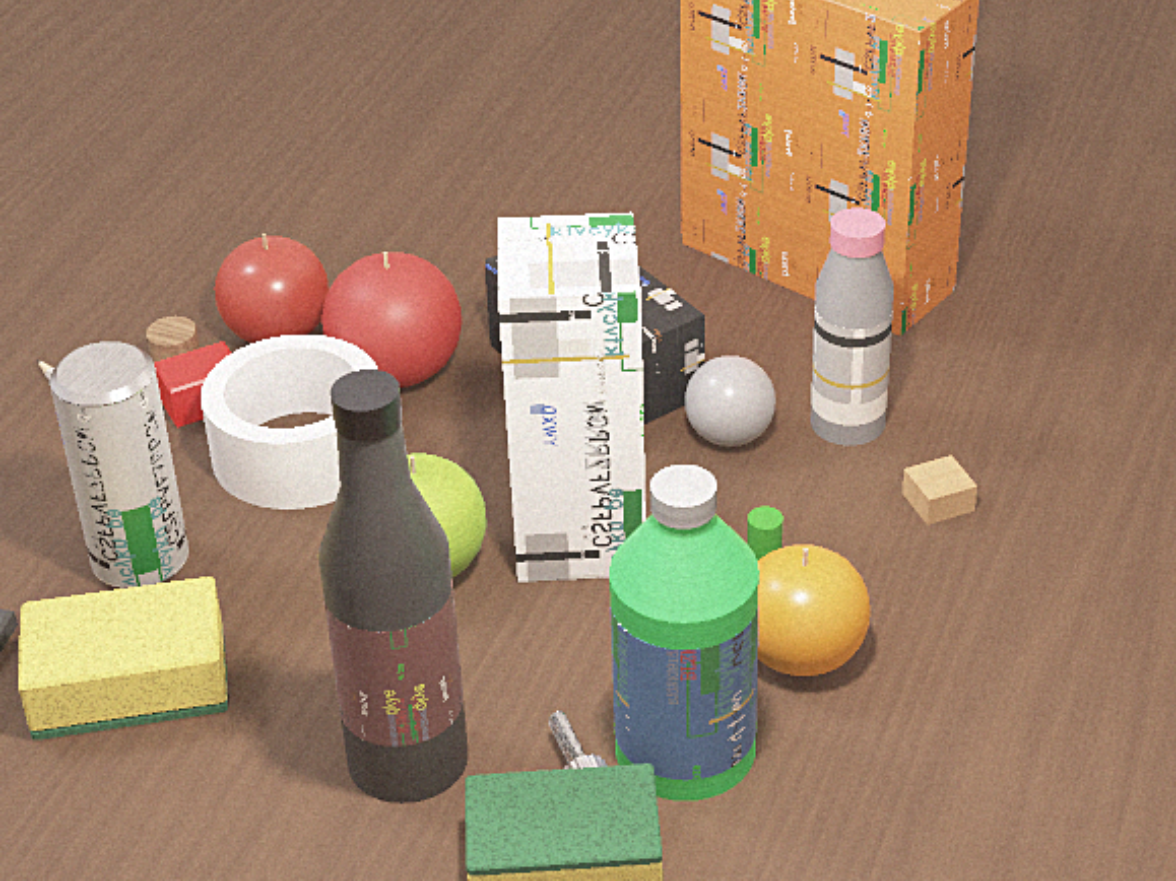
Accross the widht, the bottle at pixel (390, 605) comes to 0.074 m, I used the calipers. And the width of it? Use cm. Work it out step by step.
Real size ≈ 7.4 cm (as stated)
Answer: 7.4 cm
